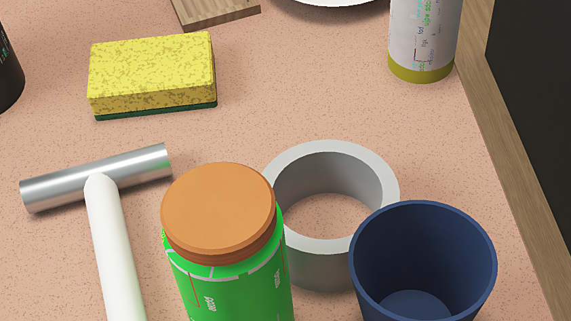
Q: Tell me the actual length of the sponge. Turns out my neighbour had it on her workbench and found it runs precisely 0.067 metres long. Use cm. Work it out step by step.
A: Real size = 6.7 cm (your figure)
There's nothing to calculate: the length is 6.7 cm.
